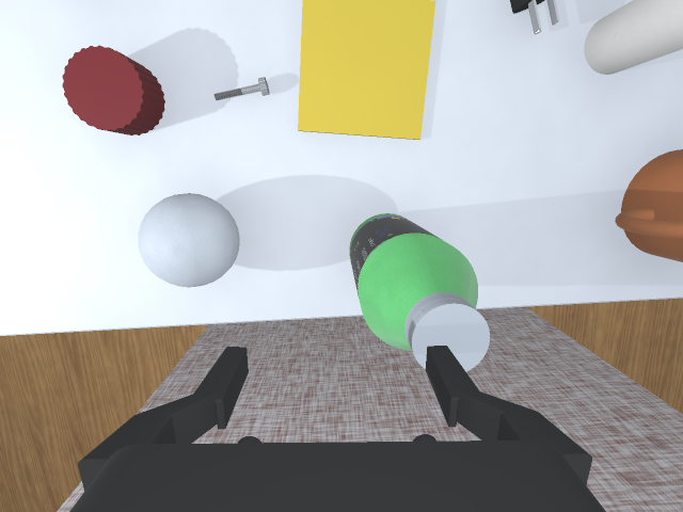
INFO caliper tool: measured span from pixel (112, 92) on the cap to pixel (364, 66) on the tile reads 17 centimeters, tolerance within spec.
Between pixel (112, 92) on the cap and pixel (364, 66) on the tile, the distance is 17 centimeters.
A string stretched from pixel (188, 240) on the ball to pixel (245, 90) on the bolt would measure 11.7 centimeters.
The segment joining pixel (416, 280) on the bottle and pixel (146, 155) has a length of 23.1 centimeters.
